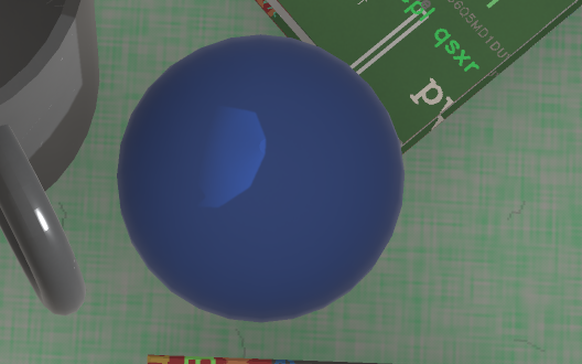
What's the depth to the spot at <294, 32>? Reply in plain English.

About 58.2 cm from the camera.

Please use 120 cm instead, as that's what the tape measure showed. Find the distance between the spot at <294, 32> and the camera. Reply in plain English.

No need to estimate: it's 120 cm.

